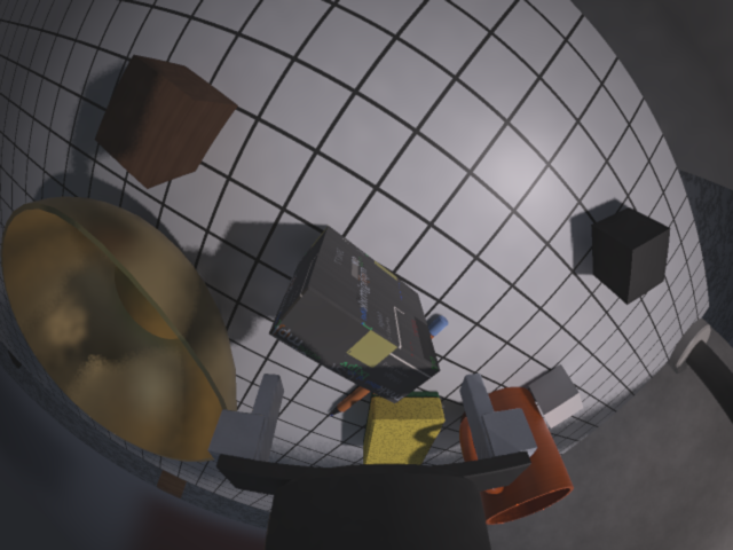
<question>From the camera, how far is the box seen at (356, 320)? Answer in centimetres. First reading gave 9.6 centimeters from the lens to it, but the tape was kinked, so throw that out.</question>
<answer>The camera sees the box seen at (356, 320) at a depth of 10.8 centimeters.</answer>
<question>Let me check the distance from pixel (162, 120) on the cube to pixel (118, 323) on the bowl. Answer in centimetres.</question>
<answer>Straight-line distance, pixel (162, 120) on the cube to pixel (118, 323) on the bowl: 19.2 centimeters.</answer>
